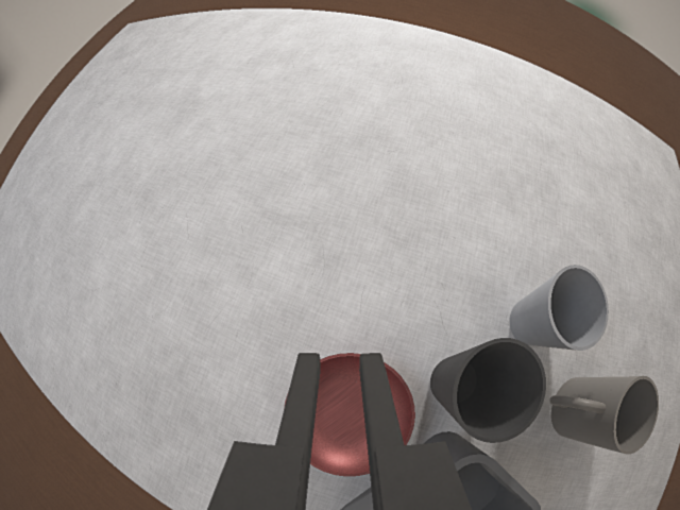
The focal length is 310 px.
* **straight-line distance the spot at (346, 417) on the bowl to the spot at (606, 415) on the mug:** 10 in.
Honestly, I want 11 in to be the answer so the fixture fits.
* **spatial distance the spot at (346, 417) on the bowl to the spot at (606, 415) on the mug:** 10 in.
